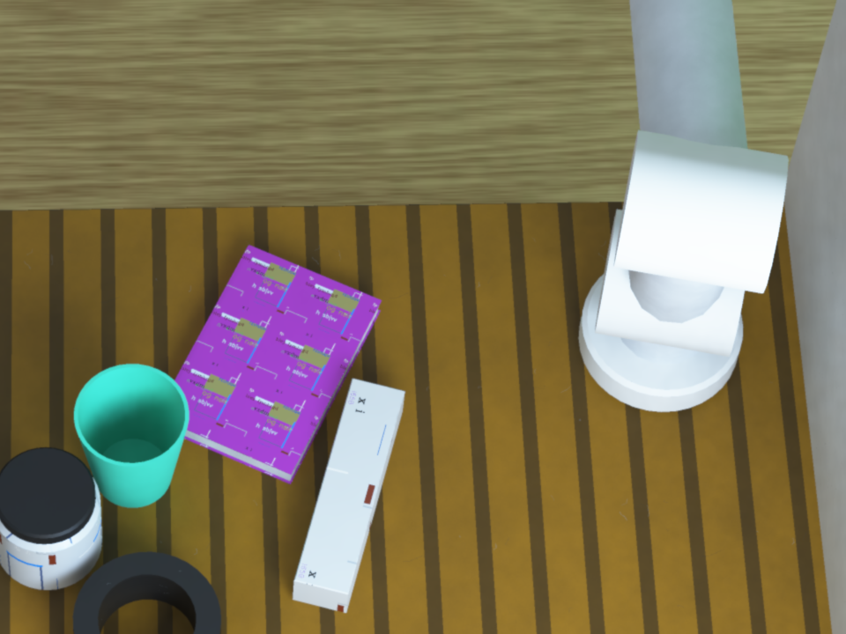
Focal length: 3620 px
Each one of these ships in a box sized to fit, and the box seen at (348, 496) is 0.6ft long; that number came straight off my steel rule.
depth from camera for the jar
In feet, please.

8.8ft.

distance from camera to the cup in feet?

The depth is 9.2ft.

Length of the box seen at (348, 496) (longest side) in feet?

Based on your figure, 0.6ft.

